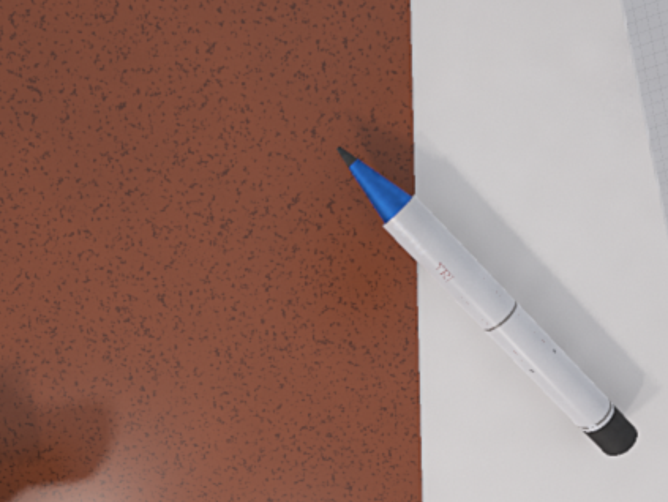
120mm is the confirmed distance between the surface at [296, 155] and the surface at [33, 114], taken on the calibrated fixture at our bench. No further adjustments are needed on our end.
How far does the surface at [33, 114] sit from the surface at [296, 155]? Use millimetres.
120
